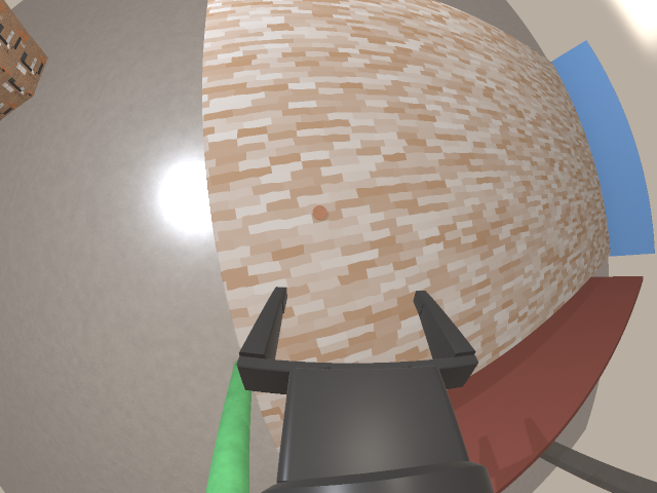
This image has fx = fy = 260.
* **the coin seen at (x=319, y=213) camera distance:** 38 cm
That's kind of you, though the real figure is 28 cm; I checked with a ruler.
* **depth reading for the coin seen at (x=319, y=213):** 28 cm
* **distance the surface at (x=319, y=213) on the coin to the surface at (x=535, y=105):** 66 cm
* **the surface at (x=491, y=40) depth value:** 43 cm
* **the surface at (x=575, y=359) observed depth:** 32 cm
